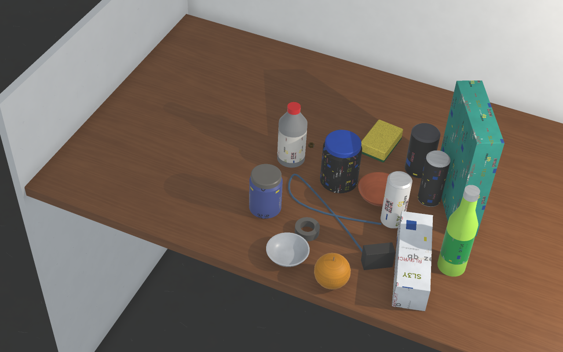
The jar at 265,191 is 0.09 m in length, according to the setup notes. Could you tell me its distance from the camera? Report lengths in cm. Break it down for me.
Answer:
True span ≈ 9.0 cm (from the question)
Endpoints: (265, 218), (266, 164)
Apparent span = √((266 - 265)² + (218 - 164)²) = 54 px
Focal length ≈ 850 px
Depth = focal length · true span / apparent span = 850 · 9.0 / 54 = 141.7 cm
